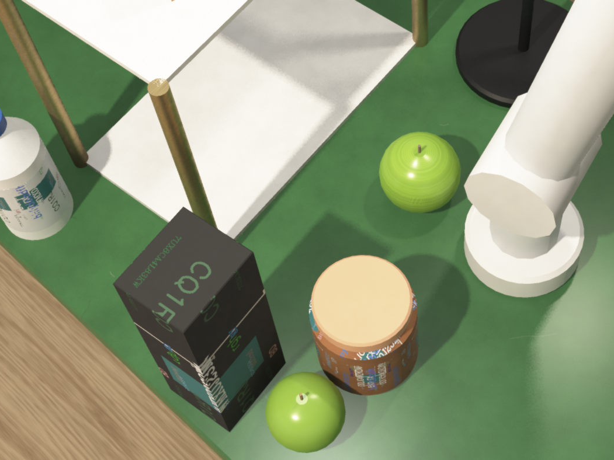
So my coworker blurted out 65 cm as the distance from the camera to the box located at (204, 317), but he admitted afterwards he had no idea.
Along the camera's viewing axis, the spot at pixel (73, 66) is 118 cm out.
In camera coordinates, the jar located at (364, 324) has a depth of 89 cm.
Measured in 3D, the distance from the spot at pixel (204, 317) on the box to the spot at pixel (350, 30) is 46 cm.
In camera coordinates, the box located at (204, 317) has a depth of 81 cm.
